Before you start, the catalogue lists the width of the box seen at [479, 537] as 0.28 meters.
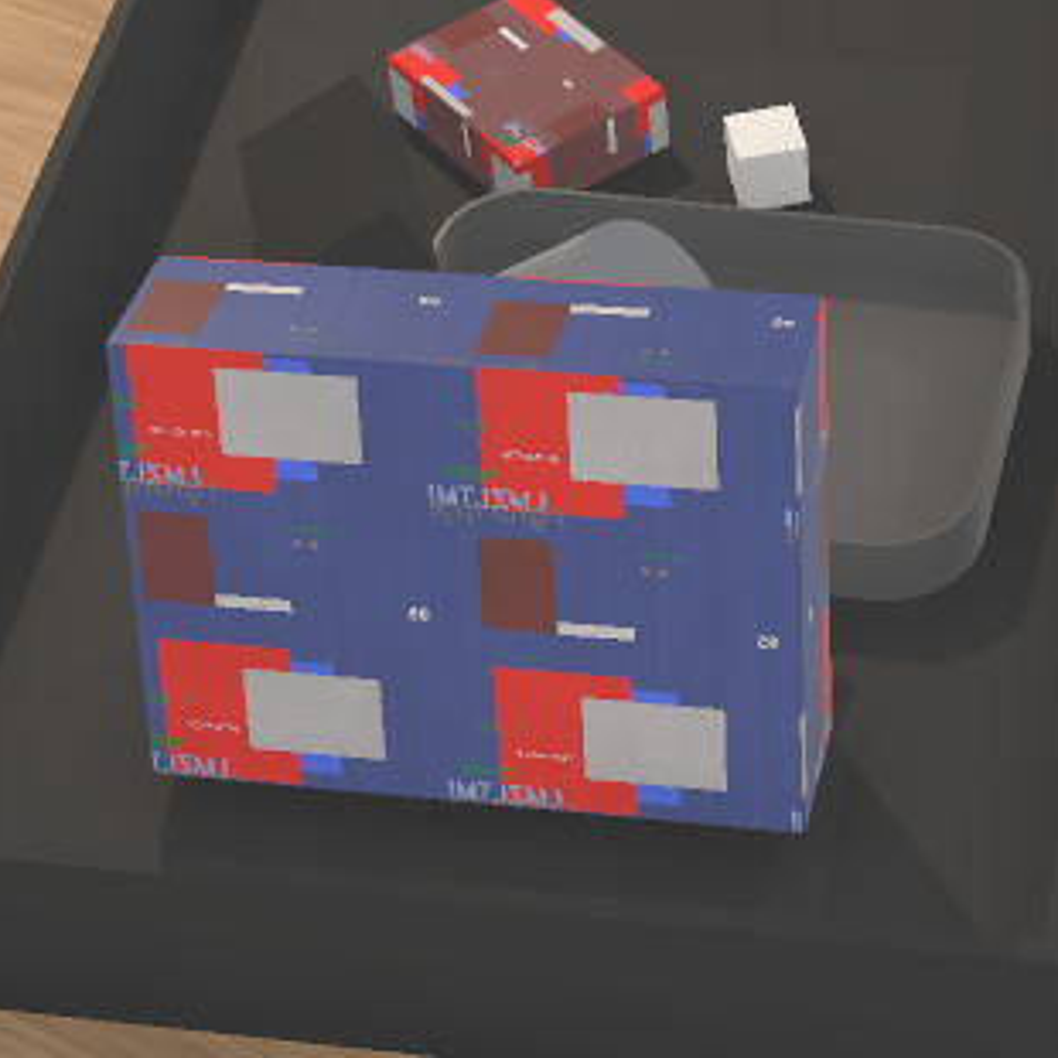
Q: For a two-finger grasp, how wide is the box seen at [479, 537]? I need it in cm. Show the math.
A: True size ≈ 28.0 cm (given)
So the width is 28.0 cm.
